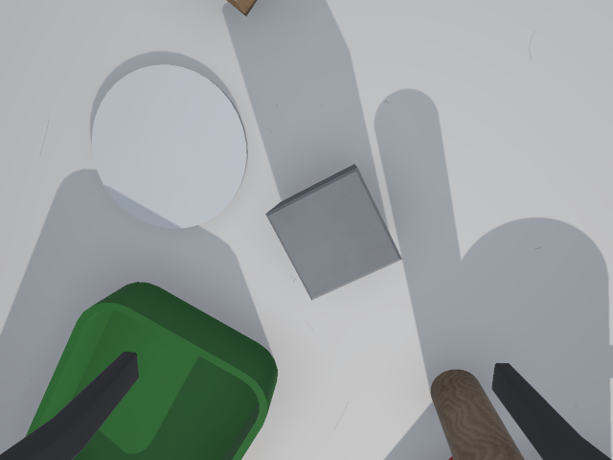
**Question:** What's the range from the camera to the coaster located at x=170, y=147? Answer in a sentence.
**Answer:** It's about 24.6 centimeters away.

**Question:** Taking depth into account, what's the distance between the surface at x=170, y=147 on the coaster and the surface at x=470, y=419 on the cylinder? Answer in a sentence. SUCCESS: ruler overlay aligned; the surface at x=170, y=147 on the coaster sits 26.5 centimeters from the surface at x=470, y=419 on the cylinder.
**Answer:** I get 26.5 centimeters.

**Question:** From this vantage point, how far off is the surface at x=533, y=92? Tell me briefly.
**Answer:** Depth: 24.1 centimeters.

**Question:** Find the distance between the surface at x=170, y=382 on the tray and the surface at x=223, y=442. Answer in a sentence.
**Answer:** I get 6.7 centimeters.

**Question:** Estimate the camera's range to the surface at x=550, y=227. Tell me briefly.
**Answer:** 25.6 centimeters.

